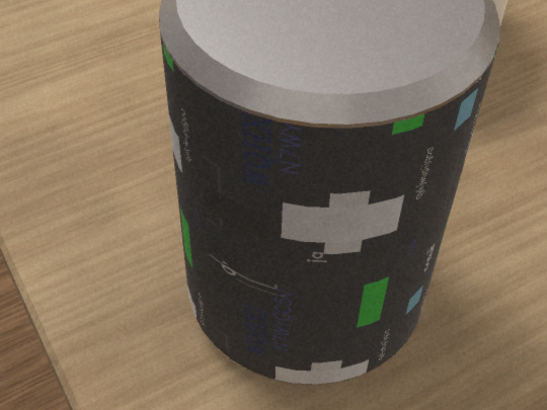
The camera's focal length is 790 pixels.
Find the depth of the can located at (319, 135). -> 150 millimetres.
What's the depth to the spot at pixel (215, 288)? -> Its depth is about 207 millimetres.
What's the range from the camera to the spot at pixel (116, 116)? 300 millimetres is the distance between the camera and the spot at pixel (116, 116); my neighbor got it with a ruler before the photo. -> Based on your figure, 300 millimetres.
